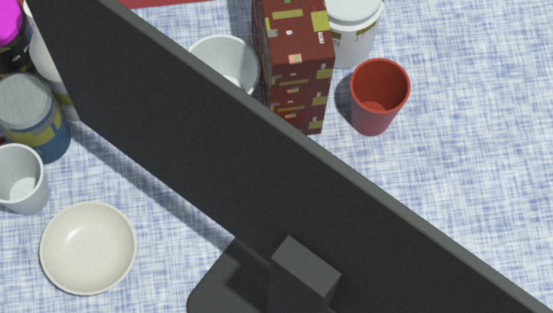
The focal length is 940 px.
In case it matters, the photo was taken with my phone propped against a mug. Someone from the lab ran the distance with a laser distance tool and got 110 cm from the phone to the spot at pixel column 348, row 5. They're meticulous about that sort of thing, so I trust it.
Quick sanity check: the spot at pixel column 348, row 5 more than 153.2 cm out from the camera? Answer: No.
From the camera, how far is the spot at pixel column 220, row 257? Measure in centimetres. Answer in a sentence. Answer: The spot at pixel column 220, row 257 has a depth from the camera of 111.8 cm.
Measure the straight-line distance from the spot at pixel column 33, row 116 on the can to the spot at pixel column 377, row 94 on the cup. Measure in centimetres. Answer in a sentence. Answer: The vector from the spot at pixel column 33, row 116 on the can to the spot at pixel column 377, row 94 on the cup has a length of 41.8 cm.
